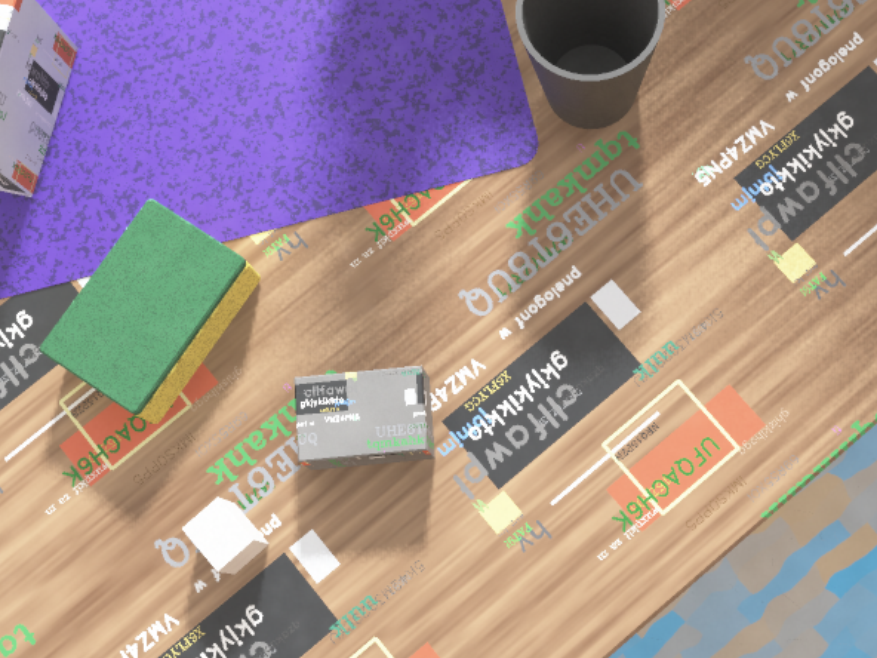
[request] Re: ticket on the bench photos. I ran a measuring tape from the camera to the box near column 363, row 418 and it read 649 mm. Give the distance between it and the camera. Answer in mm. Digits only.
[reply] 649
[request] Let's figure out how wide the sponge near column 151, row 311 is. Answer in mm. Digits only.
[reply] 67
